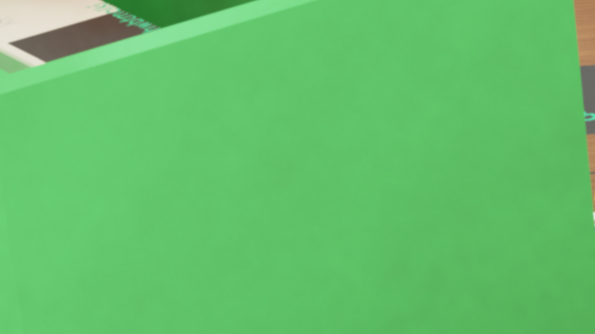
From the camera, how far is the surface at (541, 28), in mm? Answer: 1270
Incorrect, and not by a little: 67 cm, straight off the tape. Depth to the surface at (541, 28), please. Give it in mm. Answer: 670
